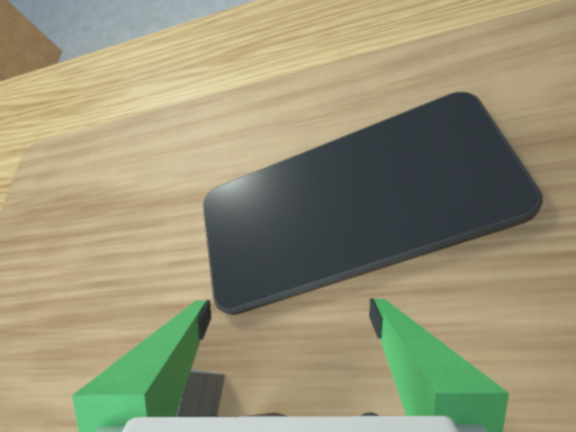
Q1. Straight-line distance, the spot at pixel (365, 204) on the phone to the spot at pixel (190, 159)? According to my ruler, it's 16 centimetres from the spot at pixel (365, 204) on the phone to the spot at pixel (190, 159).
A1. 16 centimetres

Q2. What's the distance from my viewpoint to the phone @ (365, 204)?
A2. roughly 22.8 centimetres

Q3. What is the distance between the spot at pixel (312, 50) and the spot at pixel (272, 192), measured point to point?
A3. roughly 14.6 centimetres

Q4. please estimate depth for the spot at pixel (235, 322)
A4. roughly 23.5 centimetres

